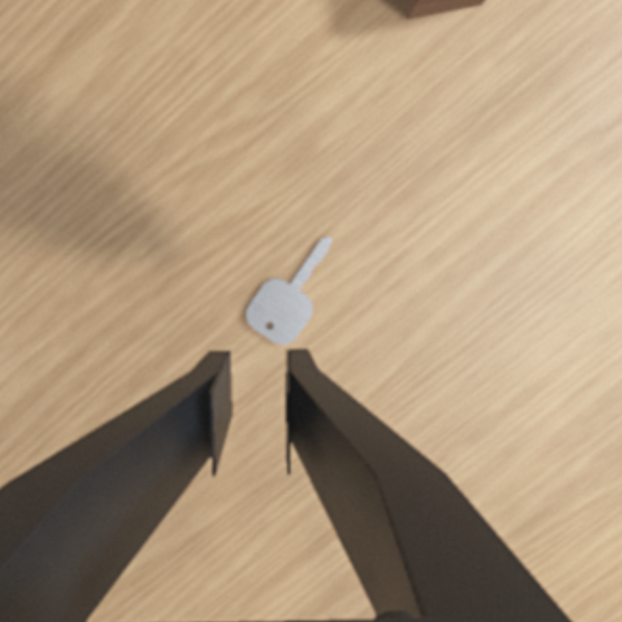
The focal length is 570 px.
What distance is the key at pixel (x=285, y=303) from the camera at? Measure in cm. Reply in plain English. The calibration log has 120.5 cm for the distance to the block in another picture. The depth of the key at pixel (x=285, y=303) is 27.5 cm.
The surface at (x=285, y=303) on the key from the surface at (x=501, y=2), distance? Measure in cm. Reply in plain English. In the real scene, the surface at (x=285, y=303) on the key and the surface at (x=501, y=2) are separated by 16.9 cm, point to point.
